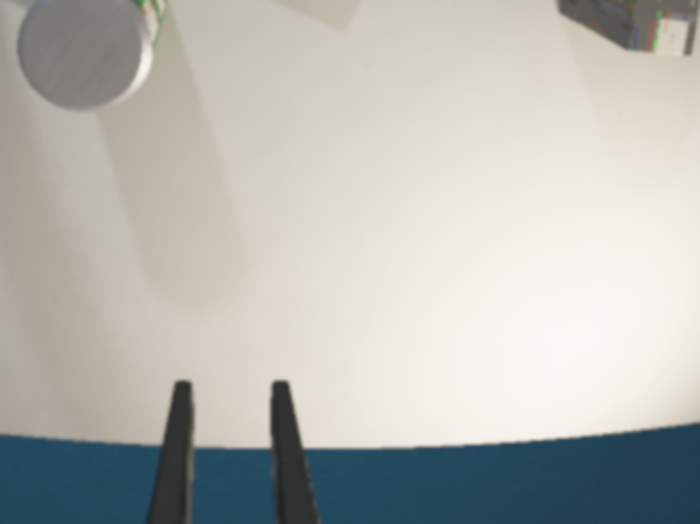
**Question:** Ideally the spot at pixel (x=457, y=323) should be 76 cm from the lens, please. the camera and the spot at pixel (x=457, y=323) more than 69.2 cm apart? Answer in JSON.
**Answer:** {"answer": false}

